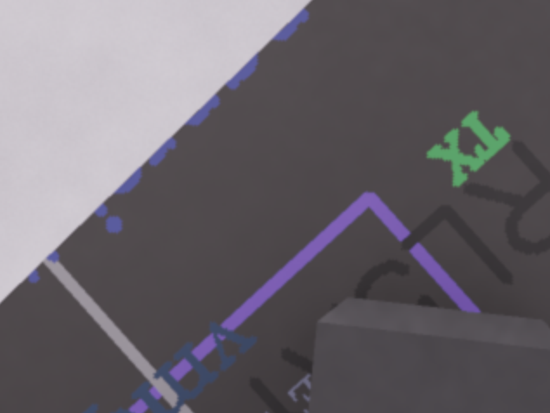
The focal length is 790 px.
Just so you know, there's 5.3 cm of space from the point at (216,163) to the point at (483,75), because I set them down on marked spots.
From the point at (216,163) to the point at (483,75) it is 5.3 cm.
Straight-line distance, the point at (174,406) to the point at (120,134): 5.4 cm.
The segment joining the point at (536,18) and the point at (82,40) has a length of 8.6 cm.
